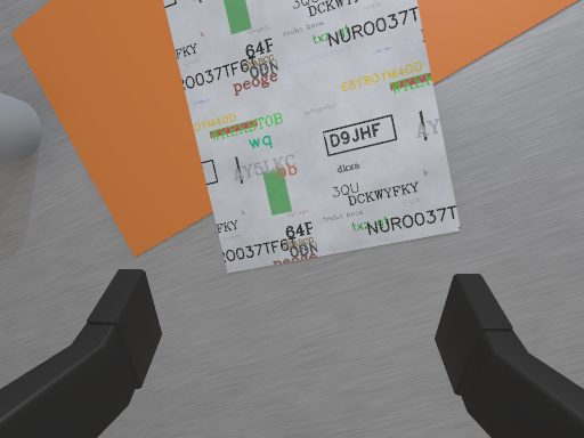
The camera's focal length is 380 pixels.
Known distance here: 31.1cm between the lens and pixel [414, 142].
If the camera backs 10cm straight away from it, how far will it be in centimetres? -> 41.1cm
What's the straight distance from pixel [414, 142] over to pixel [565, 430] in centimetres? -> 26.7cm
